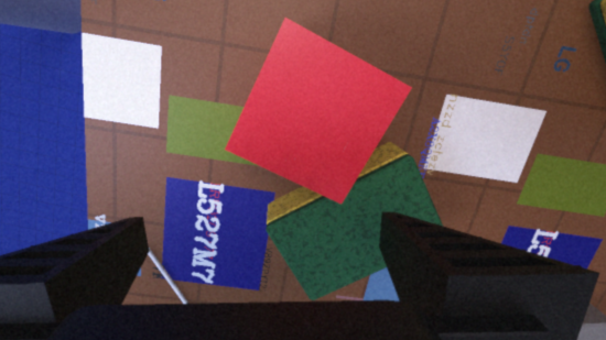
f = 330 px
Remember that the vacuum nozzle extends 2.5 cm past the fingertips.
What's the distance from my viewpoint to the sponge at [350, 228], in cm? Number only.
18.5
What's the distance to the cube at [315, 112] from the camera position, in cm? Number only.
13.9
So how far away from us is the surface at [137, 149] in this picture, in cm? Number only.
19.6
